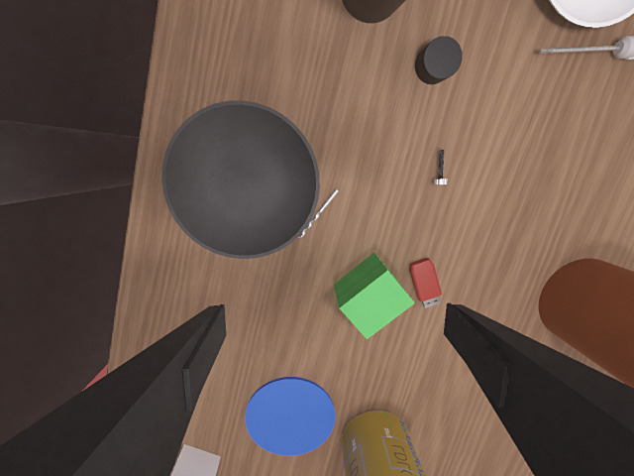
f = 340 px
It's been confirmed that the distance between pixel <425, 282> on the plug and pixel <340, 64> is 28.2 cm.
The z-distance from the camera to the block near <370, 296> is 37.5 cm.
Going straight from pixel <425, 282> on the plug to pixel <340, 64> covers 28.2 cm.
